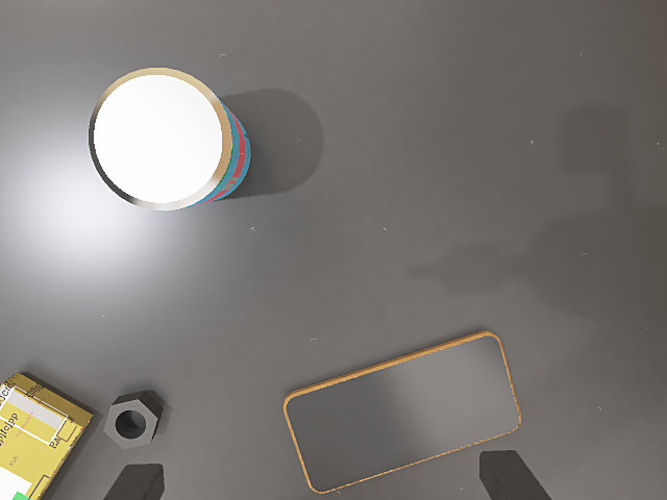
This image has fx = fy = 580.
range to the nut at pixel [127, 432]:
16 inches.
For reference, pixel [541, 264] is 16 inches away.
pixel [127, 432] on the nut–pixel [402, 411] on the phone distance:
7 inches.
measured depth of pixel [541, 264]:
16 inches.
